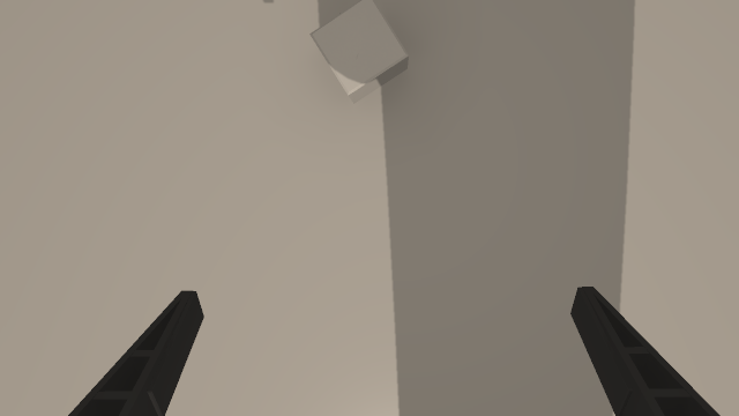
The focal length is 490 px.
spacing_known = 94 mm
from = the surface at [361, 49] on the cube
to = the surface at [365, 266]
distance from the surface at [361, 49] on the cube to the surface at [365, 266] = 94 mm.
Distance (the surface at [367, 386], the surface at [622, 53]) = 185 mm.
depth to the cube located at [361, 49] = 185 mm.
